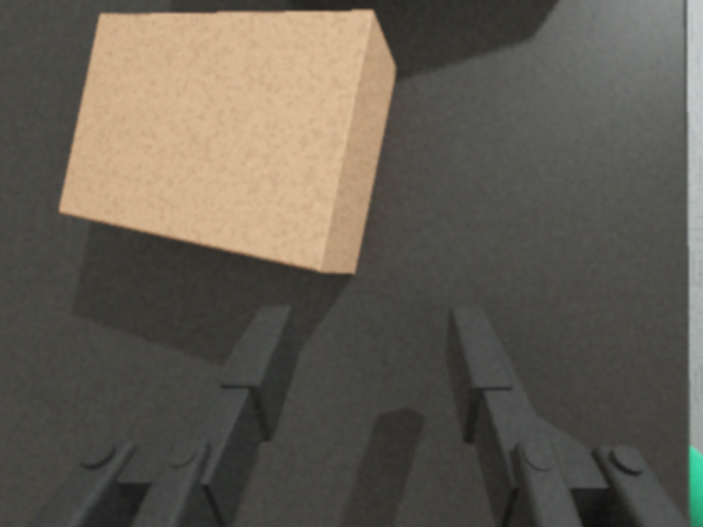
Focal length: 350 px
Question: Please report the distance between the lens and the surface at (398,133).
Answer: The camera is 0.14 m from the surface at (398,133).

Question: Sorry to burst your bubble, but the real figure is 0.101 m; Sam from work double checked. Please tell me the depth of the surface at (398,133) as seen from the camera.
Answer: The camera is 0.101 m from the surface at (398,133).

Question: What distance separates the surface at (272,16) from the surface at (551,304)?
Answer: Straight line: 0.102 m.

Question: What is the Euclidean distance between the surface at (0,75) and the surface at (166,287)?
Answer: I get 0.137 m.

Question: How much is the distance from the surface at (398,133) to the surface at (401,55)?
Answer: 0.024 m

